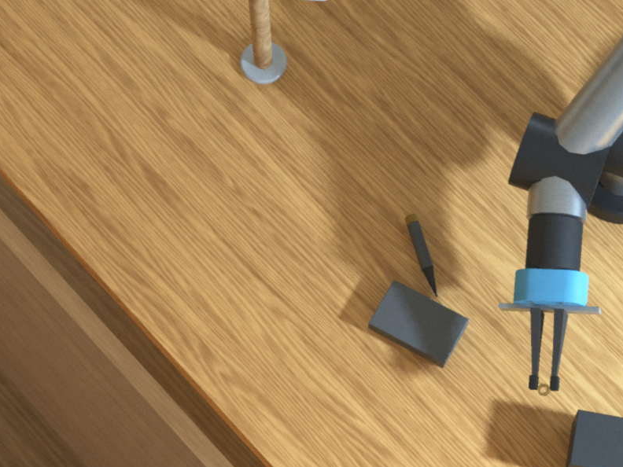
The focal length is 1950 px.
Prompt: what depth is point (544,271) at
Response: About 2.21 m.

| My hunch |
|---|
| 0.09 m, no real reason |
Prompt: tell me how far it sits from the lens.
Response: Somewhere near 2.21 m.

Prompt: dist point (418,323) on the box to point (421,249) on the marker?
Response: Straight line: 0.1 m.

